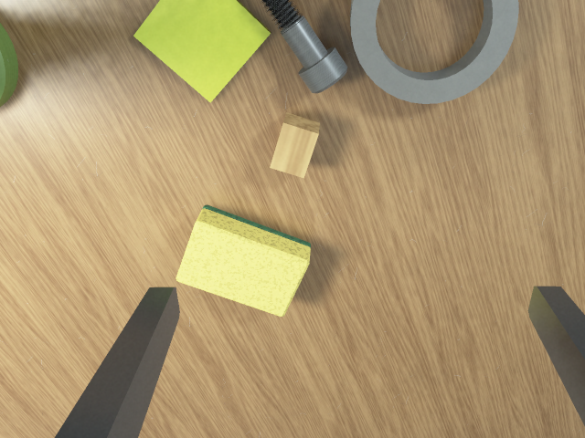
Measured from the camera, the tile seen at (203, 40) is 14.8 inches away.
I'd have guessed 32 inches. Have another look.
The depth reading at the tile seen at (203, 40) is 14.8 inches.
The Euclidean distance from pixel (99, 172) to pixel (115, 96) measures 2.6 inches.
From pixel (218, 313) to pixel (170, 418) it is 6.1 inches.
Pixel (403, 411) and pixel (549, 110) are 13.1 inches apart.
